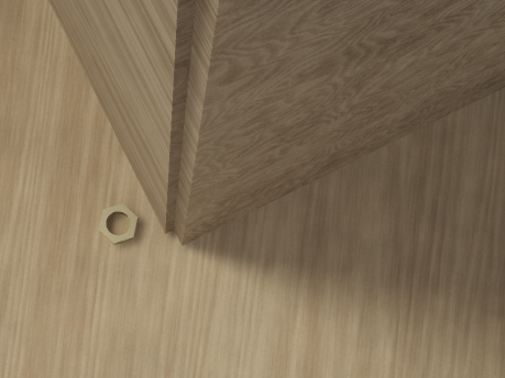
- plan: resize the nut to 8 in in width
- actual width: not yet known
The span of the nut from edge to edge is 0.6 in.
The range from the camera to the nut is 24.9 in.
